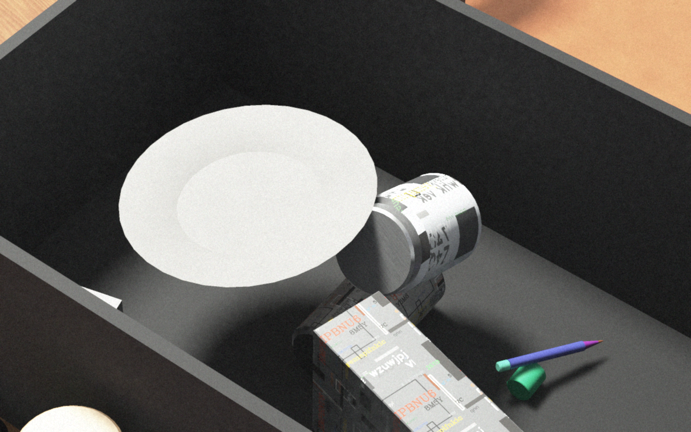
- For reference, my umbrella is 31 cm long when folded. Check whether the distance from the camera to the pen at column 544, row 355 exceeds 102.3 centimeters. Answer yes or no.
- Yes
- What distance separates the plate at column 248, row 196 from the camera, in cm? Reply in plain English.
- That's 134 centimeters.
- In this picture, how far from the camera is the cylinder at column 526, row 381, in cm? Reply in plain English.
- It's 138.7 centimeters away.
